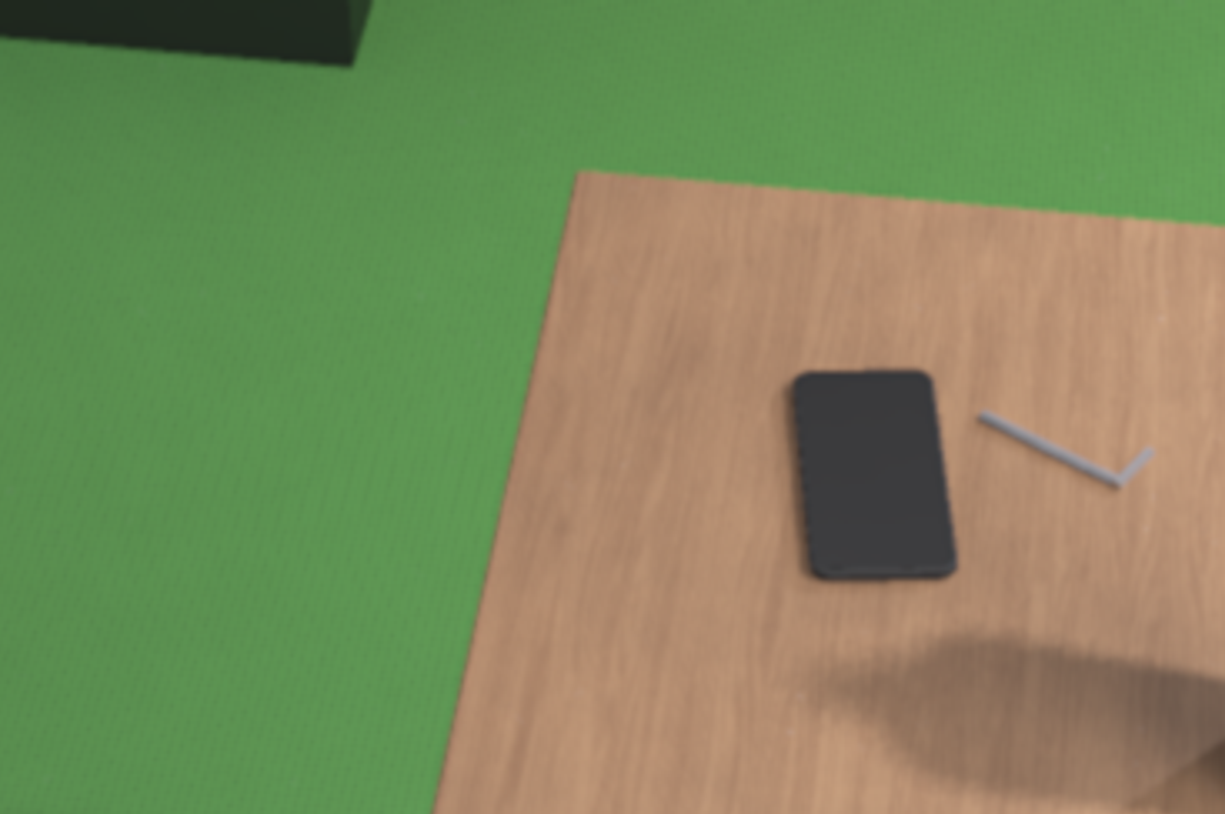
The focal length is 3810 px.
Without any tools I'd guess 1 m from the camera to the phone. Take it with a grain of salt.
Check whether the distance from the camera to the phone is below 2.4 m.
yes
